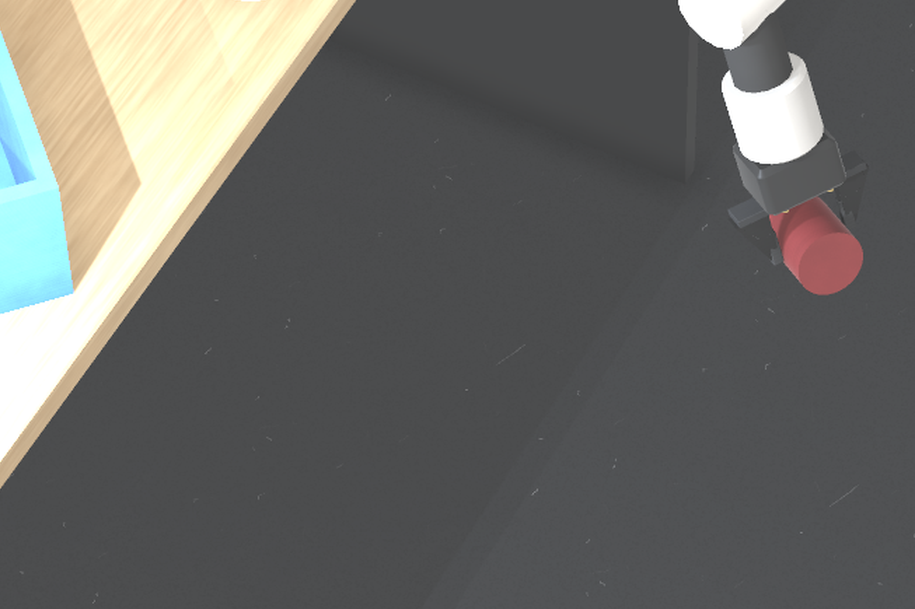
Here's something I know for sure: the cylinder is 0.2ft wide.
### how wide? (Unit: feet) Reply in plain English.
The width of the cylinder is 0.2ft.

